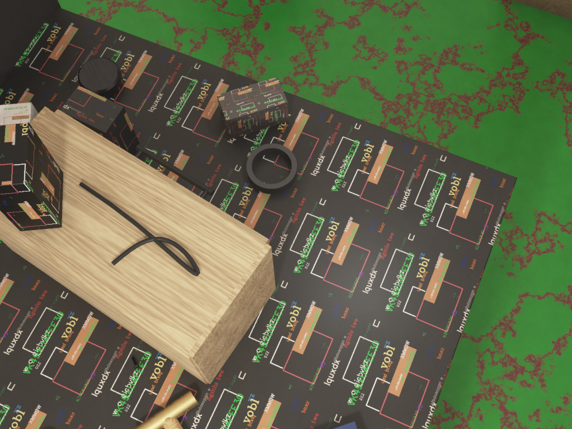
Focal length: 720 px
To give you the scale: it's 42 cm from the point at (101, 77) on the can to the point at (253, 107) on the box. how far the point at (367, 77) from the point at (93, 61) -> It comes to 138.7 cm.
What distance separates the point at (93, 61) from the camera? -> The camera is 187.5 cm from the point at (93, 61).
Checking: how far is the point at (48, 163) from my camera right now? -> 138.9 cm.
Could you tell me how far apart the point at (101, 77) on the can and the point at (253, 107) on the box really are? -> It's 42 cm.
